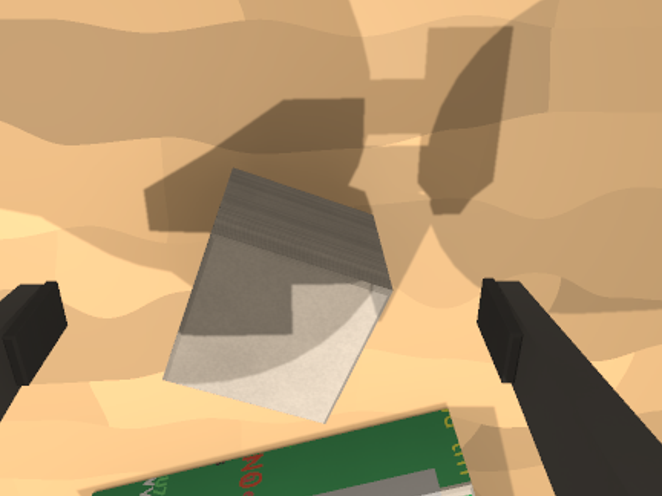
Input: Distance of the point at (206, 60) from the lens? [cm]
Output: 13.2 centimetres.
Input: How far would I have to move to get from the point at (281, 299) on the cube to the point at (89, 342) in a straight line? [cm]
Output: 8.2 centimetres.
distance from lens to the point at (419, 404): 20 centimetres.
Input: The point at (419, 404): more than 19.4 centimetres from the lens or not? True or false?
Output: True.
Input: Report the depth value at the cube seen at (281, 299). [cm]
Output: 12.7 centimetres.
